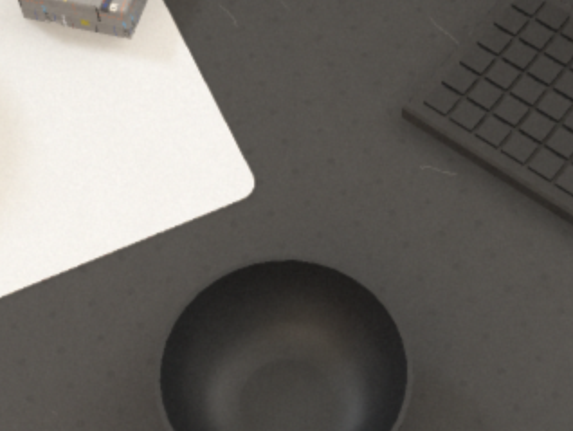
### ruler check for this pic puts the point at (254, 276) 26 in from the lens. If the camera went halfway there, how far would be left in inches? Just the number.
13

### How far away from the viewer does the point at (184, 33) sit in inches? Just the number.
30.5

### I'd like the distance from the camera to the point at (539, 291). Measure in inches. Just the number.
27.1

